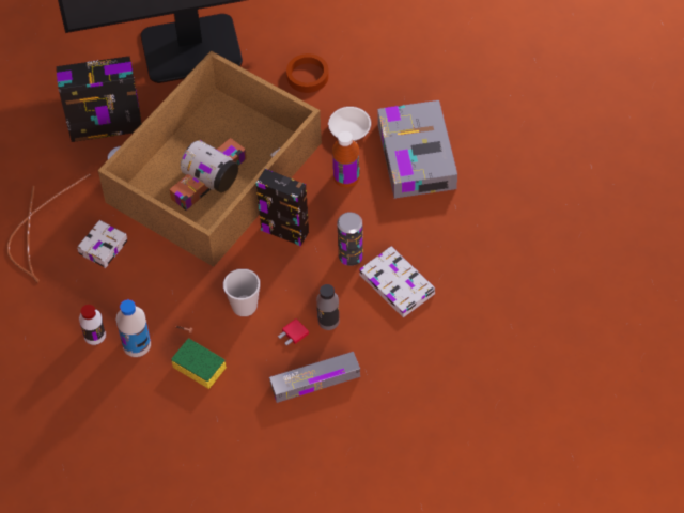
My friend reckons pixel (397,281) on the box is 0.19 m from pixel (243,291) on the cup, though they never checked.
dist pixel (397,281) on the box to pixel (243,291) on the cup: 0.33 m
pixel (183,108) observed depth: 3.94 m
